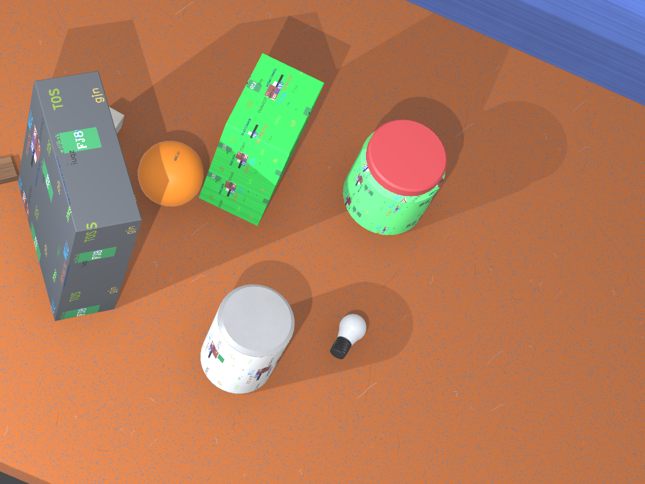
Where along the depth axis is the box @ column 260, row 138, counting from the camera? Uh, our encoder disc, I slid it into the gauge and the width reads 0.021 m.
About 1.71 m
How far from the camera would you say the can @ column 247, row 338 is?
About 1.68 m
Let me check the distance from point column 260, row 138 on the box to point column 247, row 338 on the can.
About 0.19 m
